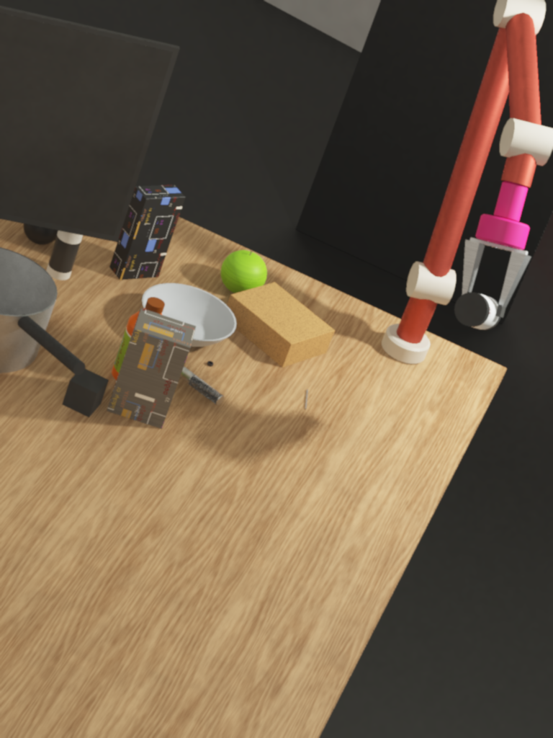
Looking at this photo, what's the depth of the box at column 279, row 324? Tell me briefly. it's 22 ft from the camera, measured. 22 ft from the camera.
